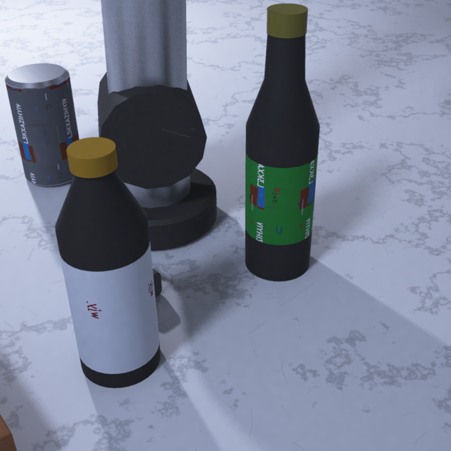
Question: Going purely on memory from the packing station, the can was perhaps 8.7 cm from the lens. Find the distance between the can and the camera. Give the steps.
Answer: True span ≈ 13.3 cm
Edge pixels: (34, 63), (58, 185)
Span in pixels = sqrt((58 - 34)^2 + (185 - 63)^2) = 124 px
Focal length ≈ 640 px
Depth = focal length * true span / span in pixels = 640 * 13.3 / 124 = 68.6 cm
